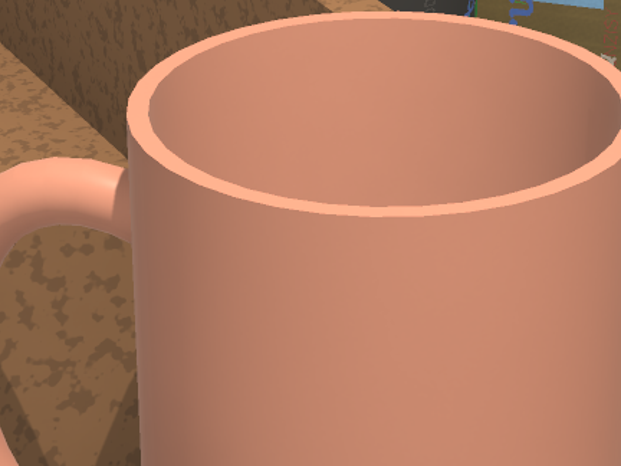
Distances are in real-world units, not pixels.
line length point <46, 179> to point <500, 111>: 7 cm
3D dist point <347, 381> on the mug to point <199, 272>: 2.5 cm
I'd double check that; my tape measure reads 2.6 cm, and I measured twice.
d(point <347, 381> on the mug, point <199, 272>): 2.6 cm
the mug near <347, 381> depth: 36.6 cm
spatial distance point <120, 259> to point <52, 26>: 23.3 cm
